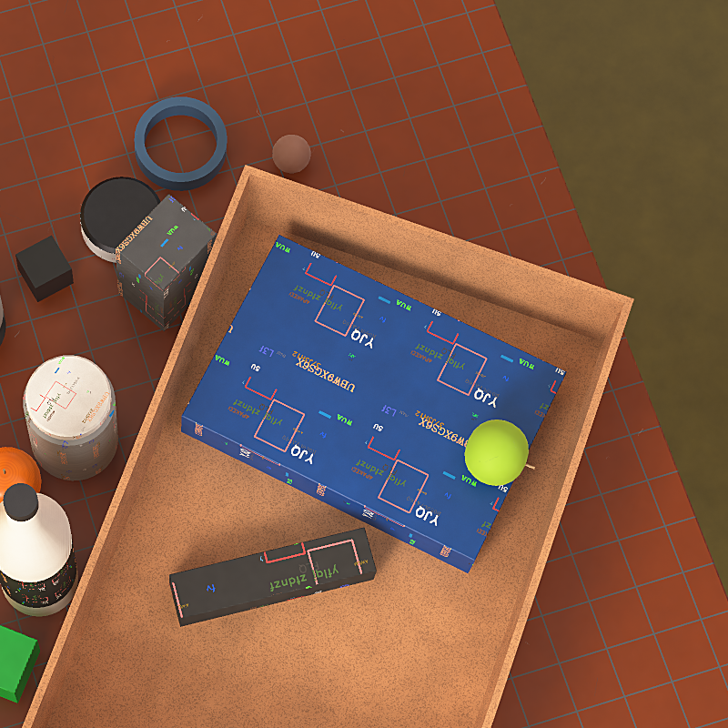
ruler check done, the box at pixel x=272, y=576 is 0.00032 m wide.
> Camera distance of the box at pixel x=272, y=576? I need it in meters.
2.24 m
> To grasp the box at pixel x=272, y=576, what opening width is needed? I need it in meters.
0.00032 m can't be right. It looks like about 0.05 m.
